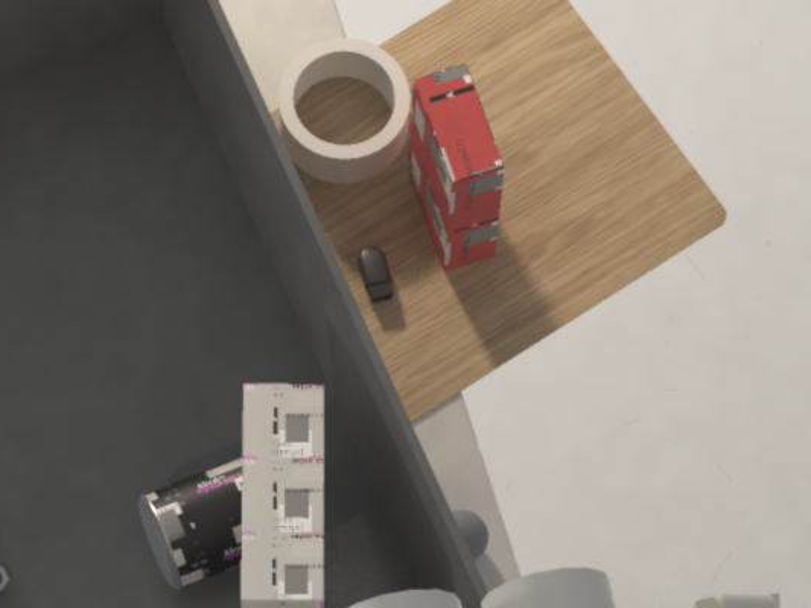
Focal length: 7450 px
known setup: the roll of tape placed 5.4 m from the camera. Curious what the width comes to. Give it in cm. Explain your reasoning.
Distance from the camera: about 540.0 cm (from the question)
Endpoints: (279, 110), (408, 110)
Span in the image = 408 - 279 = 129 px
True span = distance from the camera * span in the image / focal length = 540.0 * 129 / 7450 = 9.4 cm
